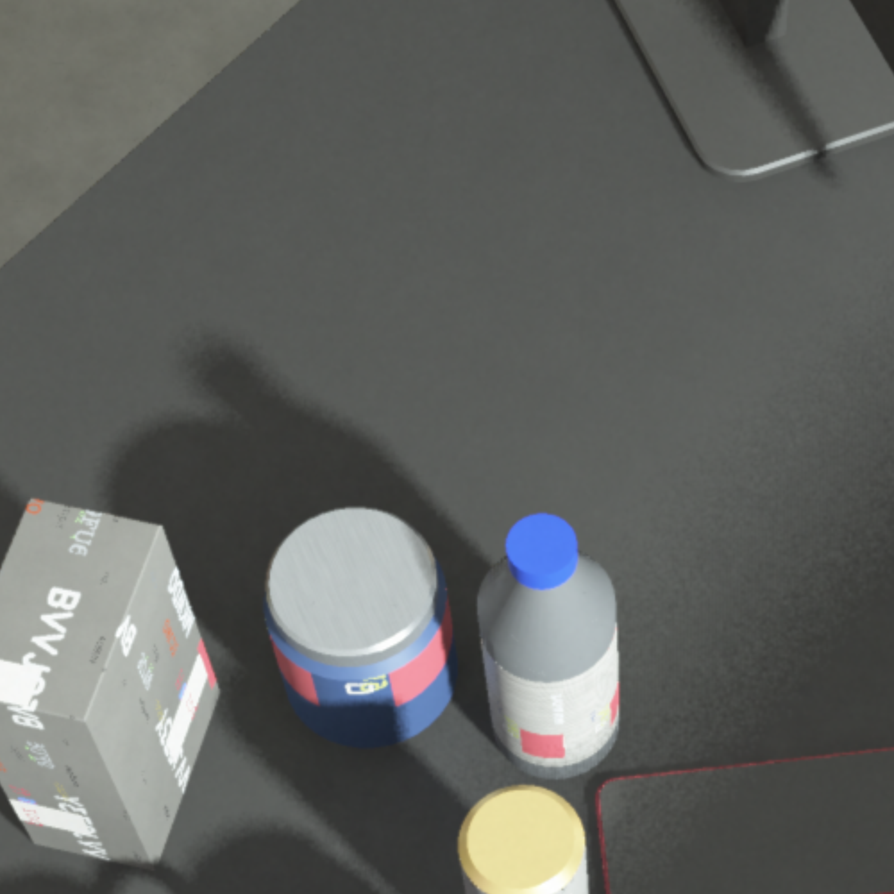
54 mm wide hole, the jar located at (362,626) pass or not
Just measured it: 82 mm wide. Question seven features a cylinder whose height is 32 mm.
no
